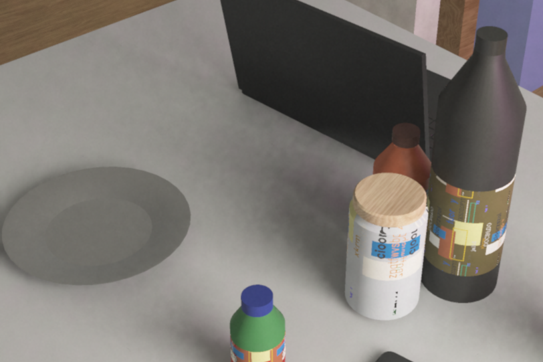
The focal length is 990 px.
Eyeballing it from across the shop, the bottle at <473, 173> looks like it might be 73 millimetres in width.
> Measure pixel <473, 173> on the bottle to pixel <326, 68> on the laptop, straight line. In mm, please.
approximately 324 millimetres
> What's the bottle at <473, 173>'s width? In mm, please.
approximately 86 millimetres
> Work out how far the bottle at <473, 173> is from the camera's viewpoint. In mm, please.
approximately 982 millimetres
